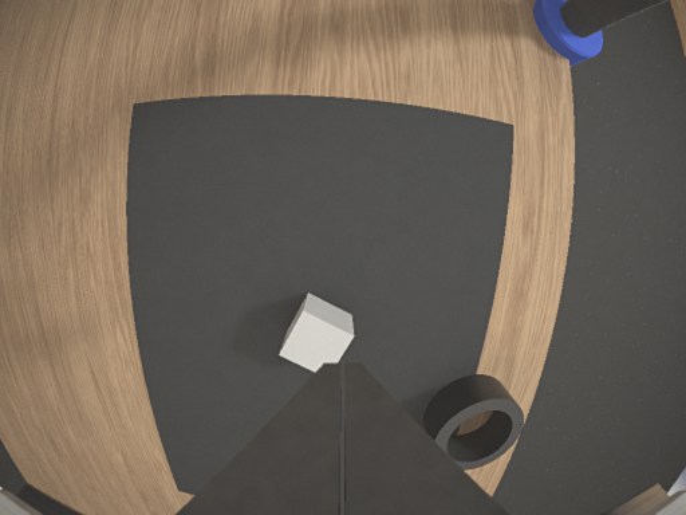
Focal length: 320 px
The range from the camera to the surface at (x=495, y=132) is 26.7 centimetres.
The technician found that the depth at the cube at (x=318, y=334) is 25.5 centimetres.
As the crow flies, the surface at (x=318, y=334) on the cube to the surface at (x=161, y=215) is 18.8 centimetres.
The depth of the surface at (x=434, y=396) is 32.1 centimetres.
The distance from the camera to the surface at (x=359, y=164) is 27.3 centimetres.
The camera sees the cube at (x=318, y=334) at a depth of 25.5 centimetres.
